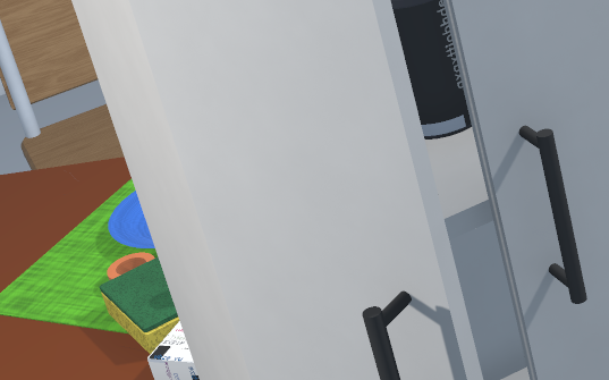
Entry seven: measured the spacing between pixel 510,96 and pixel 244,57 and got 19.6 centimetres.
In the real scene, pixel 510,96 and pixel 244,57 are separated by 19.6 centimetres, point to point.
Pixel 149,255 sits 157.8 centimetres from the camera.
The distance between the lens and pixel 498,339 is 126.8 centimetres.
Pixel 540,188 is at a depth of 99.8 centimetres.
